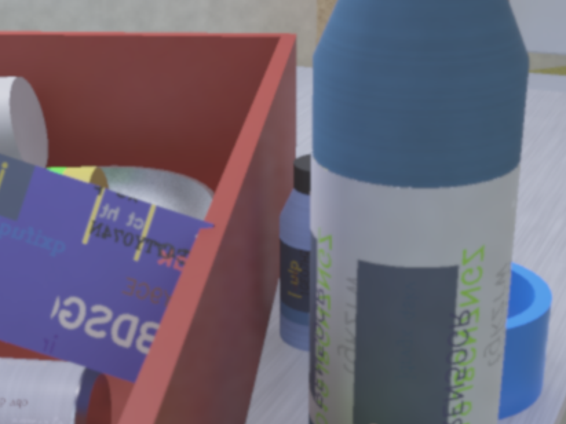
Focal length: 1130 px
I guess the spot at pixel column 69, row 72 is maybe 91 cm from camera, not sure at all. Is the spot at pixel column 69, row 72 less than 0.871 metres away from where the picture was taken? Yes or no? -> yes
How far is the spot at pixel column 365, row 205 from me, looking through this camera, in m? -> 0.396
